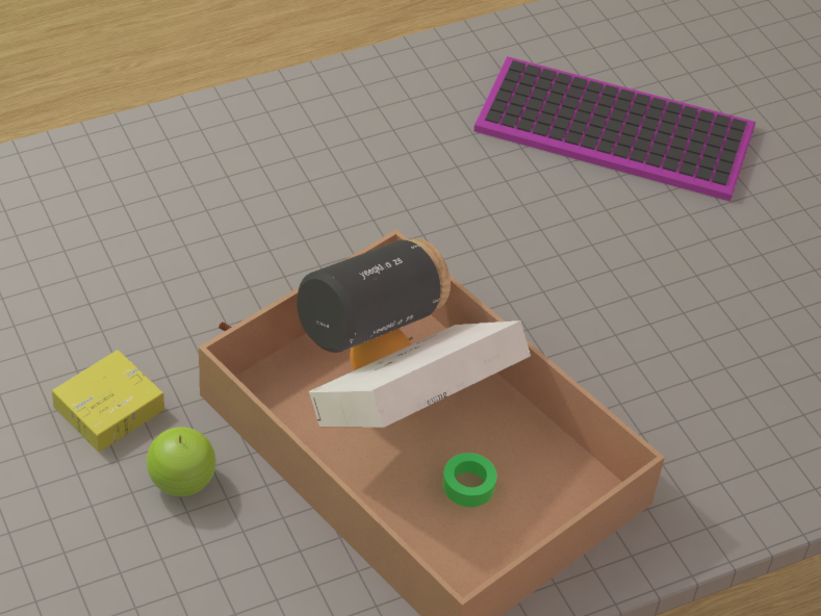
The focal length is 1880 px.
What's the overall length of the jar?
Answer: 0.5 feet
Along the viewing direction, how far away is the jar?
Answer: 5.9 feet
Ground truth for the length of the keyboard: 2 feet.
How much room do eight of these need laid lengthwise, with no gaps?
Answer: 16 feet
